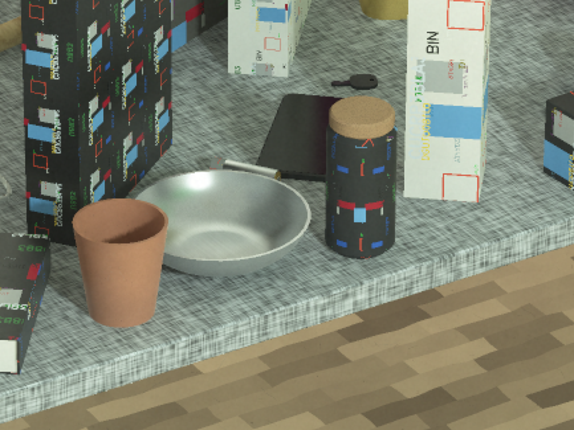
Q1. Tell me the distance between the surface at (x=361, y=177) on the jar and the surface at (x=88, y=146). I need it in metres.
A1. Roughly 0.25 m

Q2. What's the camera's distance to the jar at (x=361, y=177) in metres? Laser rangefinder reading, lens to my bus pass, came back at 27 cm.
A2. Roughly 3.63 m

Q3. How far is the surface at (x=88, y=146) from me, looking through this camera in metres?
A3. Roughly 3.66 m

